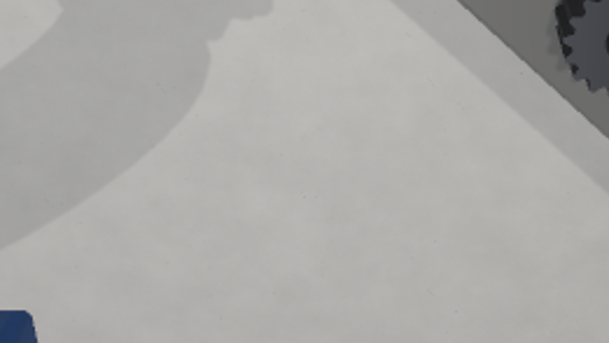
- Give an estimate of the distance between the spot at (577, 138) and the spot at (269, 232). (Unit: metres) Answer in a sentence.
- The 3D distance between the spot at (577, 138) and the spot at (269, 232) comes to 0.38 m.
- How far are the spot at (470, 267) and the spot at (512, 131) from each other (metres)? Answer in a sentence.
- The straight-line distance between the spot at (470, 267) and the spot at (512, 131) is 0.2 m.
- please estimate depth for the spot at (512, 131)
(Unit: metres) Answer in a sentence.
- The camera sees the spot at (512, 131) at a depth of 1.41 m.
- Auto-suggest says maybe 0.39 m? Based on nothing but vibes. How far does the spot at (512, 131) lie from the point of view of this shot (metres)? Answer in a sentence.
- The depth of the spot at (512, 131) is 1.41 m.
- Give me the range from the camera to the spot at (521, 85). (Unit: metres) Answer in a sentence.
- The camera sees the spot at (521, 85) at a depth of 1.38 m.
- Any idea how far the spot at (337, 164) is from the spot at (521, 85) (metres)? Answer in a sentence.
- The distance from the spot at (337, 164) to the spot at (521, 85) is 0.23 m.
